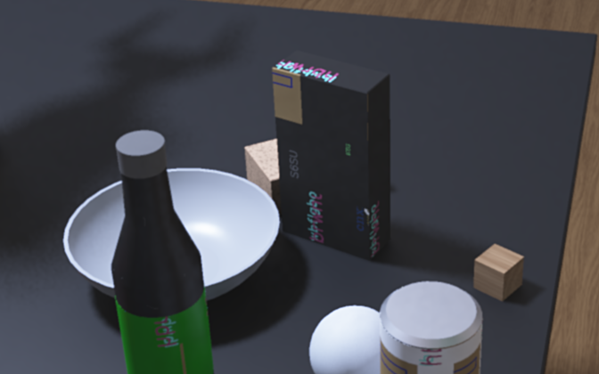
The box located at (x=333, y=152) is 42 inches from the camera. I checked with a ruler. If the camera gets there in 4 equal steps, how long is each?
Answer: 10.5 inches
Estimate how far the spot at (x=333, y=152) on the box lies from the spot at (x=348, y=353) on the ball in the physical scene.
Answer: about 8.6 inches
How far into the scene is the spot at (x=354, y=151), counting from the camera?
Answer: about 41.4 inches
